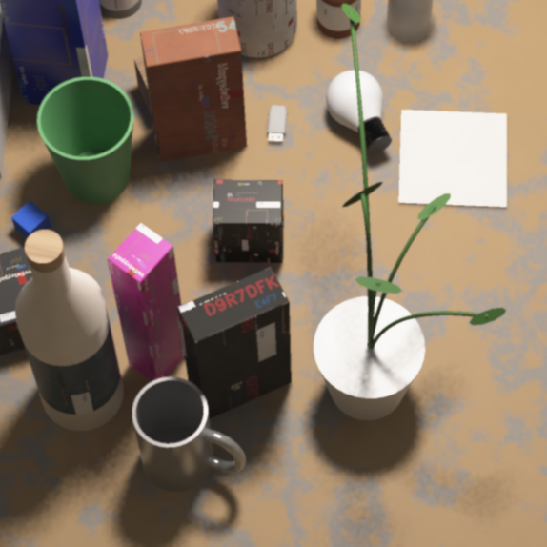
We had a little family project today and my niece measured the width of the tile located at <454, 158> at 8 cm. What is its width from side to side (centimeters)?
8
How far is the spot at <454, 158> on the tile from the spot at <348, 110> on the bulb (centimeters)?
9
